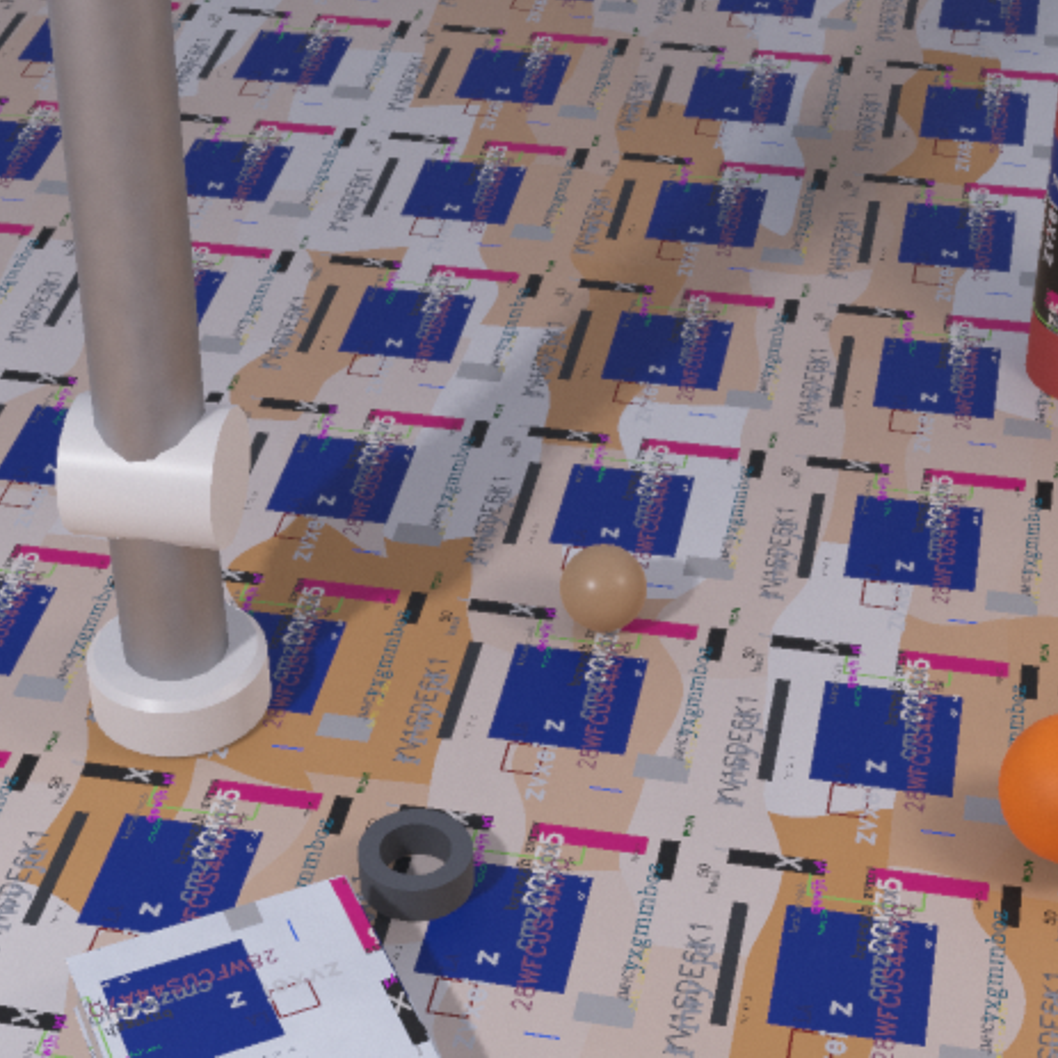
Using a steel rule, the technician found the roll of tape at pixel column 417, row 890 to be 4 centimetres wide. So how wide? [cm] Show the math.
True size ≈ 4.0 cm, as given
There's nothing to calculate: the width is 4.0 cm.
